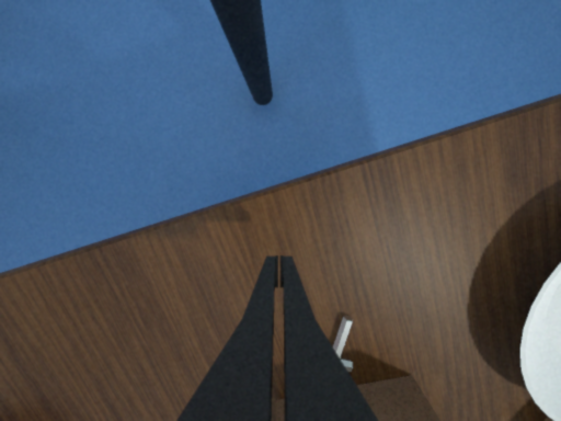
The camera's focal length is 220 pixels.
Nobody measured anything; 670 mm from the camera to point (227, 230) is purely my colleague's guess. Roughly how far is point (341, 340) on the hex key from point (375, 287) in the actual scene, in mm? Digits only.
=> 43
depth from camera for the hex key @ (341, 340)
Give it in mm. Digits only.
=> 153
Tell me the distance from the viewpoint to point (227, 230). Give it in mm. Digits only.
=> 144
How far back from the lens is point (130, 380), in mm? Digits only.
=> 169
